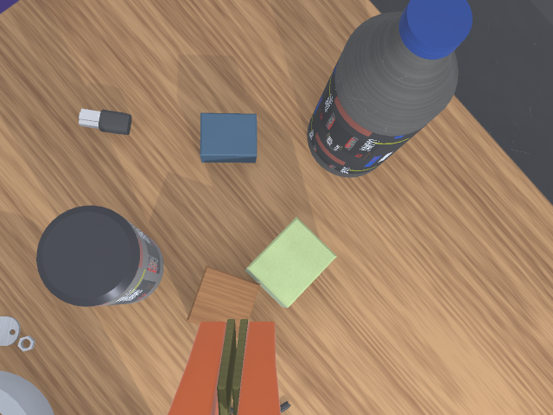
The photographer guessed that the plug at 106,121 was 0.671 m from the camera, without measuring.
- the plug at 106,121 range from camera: 0.454 m
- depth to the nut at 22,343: 0.437 m
